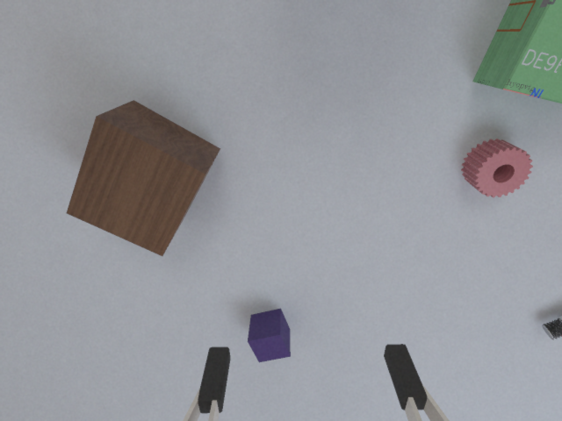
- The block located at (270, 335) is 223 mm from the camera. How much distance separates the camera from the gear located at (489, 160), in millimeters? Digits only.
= 165
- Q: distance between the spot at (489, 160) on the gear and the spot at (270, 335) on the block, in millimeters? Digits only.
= 173
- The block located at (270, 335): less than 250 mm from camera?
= yep
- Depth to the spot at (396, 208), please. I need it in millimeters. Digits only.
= 198
